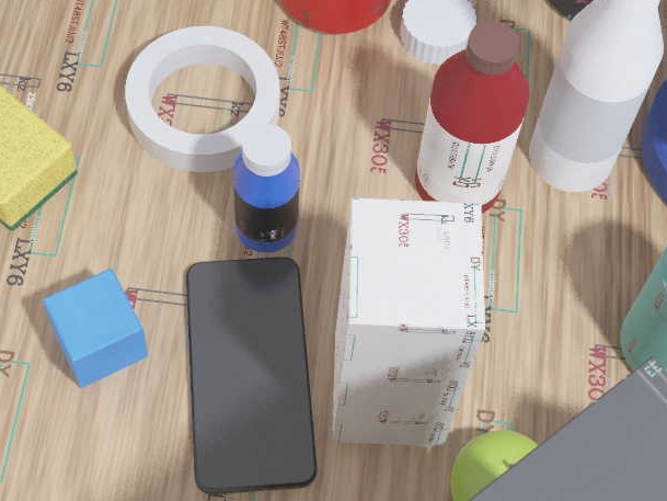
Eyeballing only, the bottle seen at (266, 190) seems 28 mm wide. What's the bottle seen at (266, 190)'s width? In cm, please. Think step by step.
Distance ≈ 84.3 cm
Edges: (233, 188), (298, 188)
Apparent size = 298 - 233 = 65 px
Focal length ≈ 1340 px
Real size = distance * apparent size / focal length = 84.3 * 65 / 1340 = 4.1 cm
